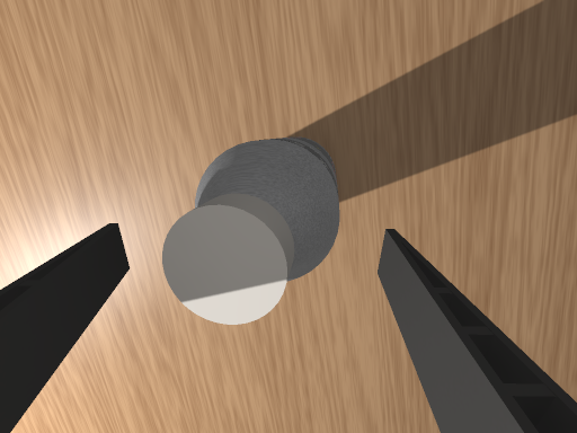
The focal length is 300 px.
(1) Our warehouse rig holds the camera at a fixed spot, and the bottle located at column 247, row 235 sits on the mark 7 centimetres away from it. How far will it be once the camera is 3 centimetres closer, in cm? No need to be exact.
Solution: 4 centimetres
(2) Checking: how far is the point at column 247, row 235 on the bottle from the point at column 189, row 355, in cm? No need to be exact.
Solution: 26 centimetres
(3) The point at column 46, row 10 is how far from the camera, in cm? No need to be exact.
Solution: 22 centimetres
